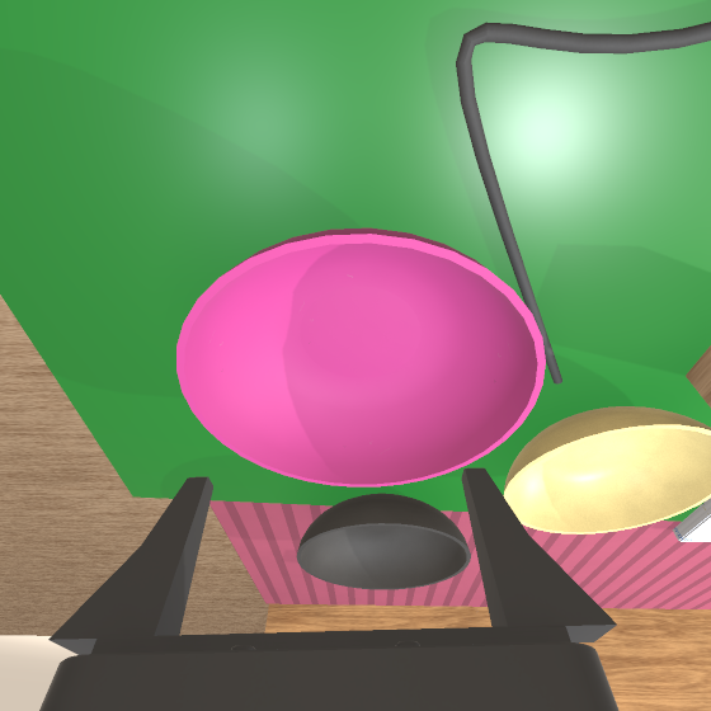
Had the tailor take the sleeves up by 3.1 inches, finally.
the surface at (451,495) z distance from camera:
12.3 inches
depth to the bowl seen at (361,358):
8.2 inches
